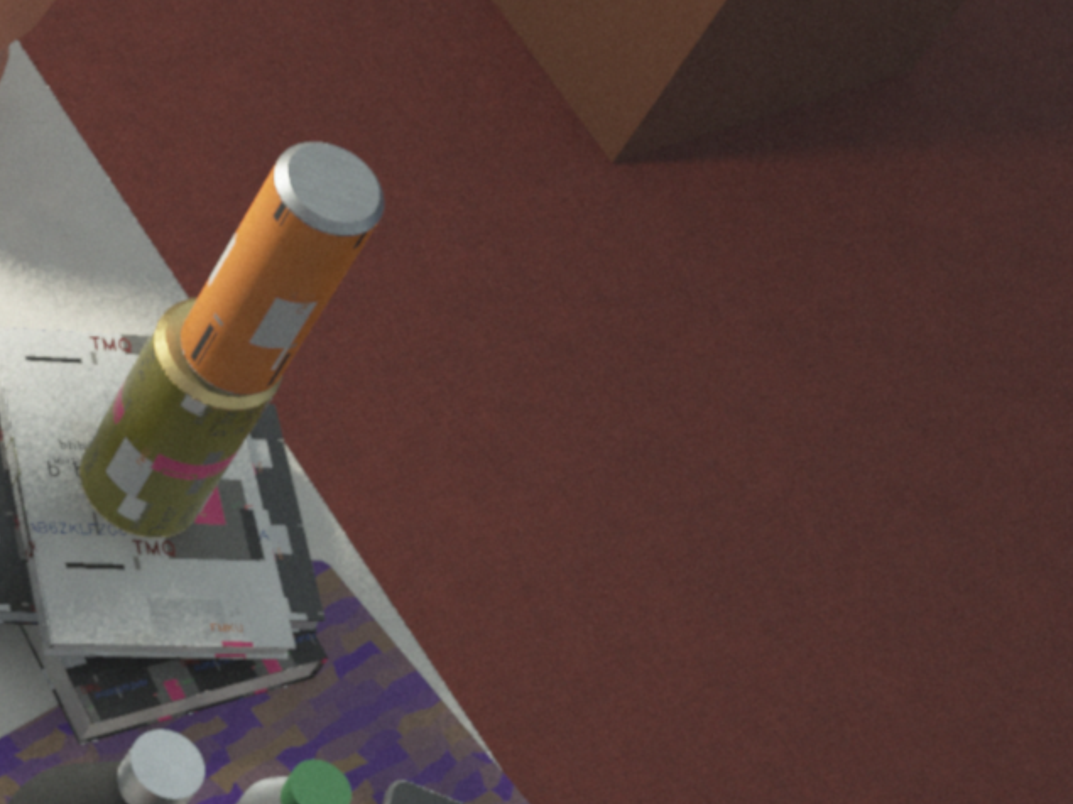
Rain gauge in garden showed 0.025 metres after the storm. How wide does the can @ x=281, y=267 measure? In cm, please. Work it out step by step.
Depth: about 155.6 cm
Edge pixels: (232, 240), (329, 298)
Apparent size = sqrt((329 - 232)^2 + (298 - 240)^2) = 113 px
Focal length: about 3410 px
True size = depth * apparent size / focal length = 155.6 * 113 / 3410 = 5.2 cm
